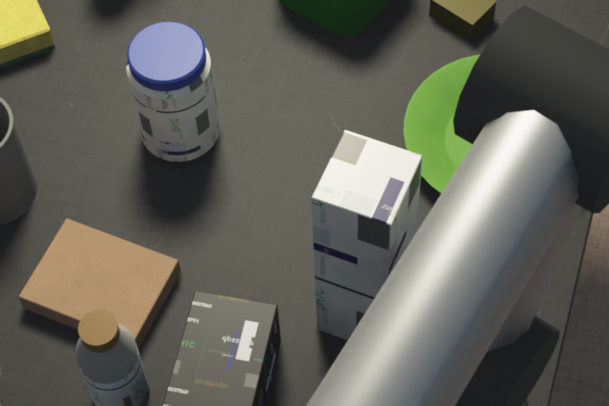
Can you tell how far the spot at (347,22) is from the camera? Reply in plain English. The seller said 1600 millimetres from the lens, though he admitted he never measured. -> The scene depth at the spot at (347,22) is 1283 millimetres.
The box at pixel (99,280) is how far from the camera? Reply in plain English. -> The range from the camera to the box at pixel (99,280) is 1139 millimetres.
